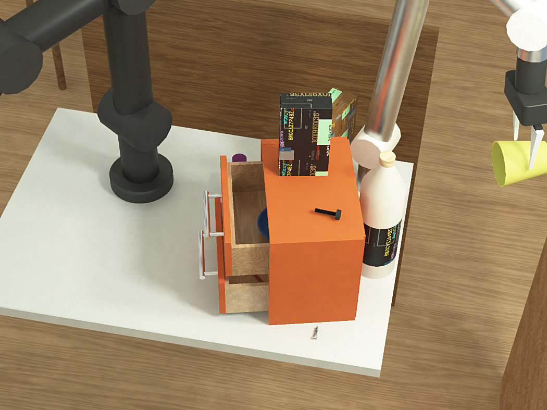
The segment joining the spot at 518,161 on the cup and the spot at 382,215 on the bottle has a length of 0.28m.
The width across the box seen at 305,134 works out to 0.09m.
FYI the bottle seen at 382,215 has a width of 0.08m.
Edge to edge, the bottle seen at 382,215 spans 0.08m.
